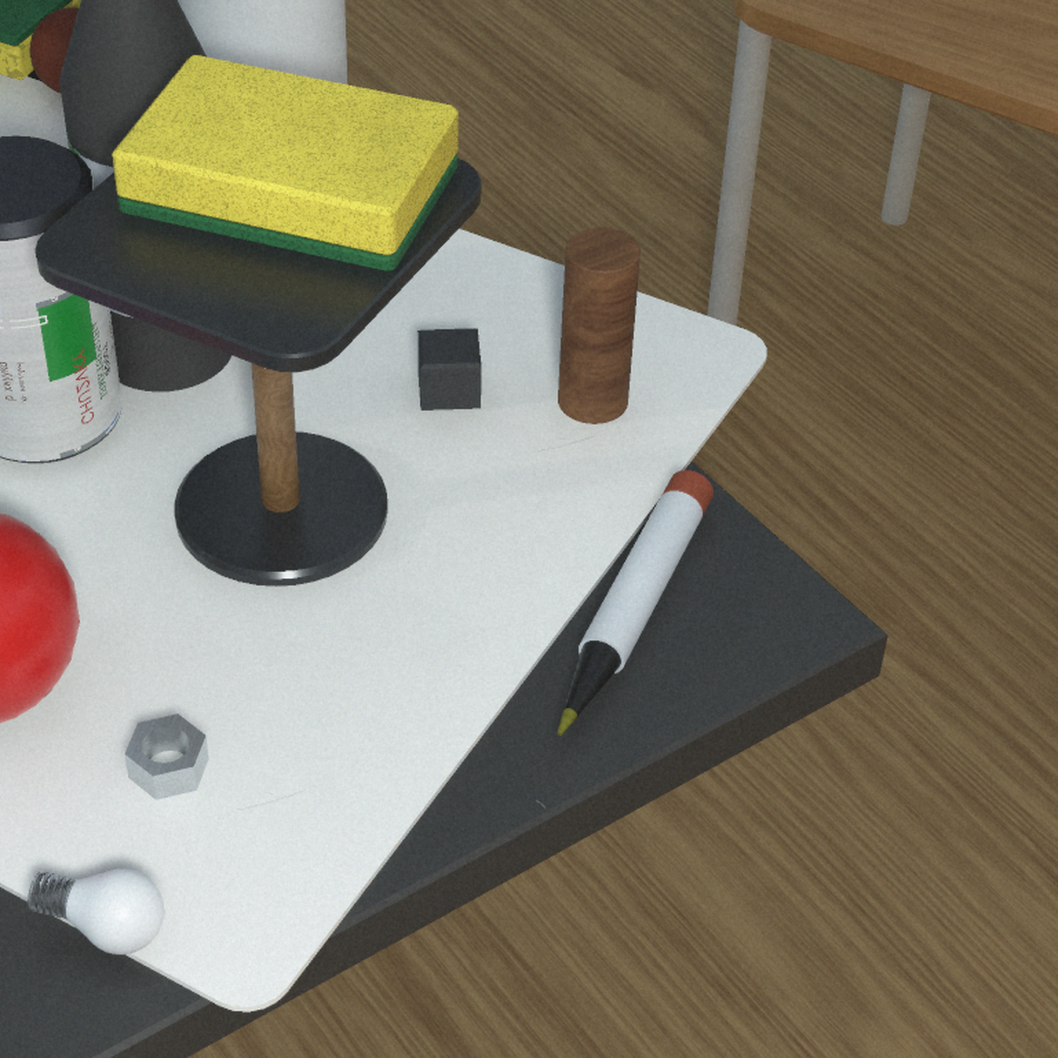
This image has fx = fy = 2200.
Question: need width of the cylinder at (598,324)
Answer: 28 mm.

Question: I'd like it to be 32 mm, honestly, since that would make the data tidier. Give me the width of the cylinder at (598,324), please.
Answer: 28 mm.

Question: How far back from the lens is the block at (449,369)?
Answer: 909 mm.

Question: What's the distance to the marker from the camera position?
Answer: 827 mm.

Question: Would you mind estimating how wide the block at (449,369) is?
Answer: 26 mm.

